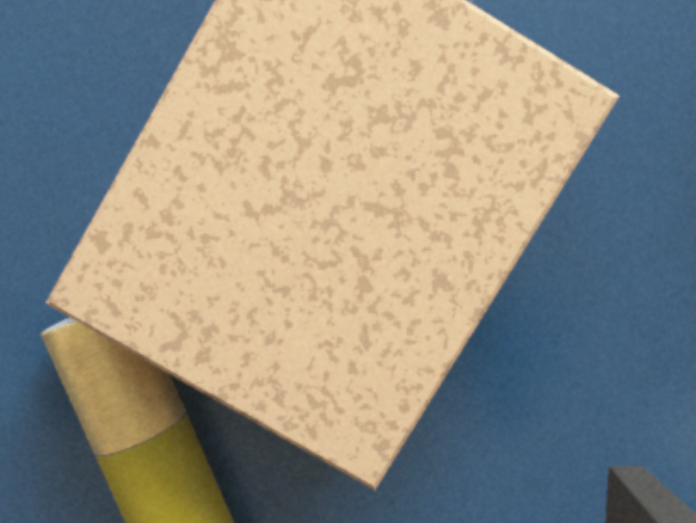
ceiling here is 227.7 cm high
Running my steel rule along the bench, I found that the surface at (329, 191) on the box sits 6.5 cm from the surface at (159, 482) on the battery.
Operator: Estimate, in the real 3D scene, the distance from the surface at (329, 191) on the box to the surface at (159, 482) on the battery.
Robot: 6.5 cm
